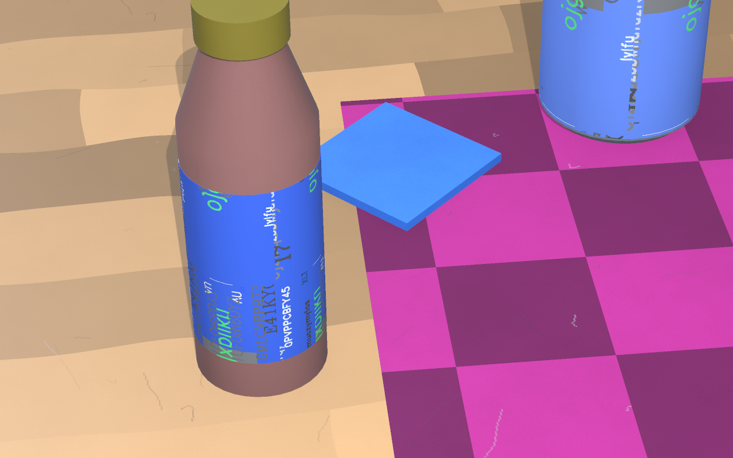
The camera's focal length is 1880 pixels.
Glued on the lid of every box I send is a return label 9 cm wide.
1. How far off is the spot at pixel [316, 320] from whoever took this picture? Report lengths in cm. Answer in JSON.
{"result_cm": 63}
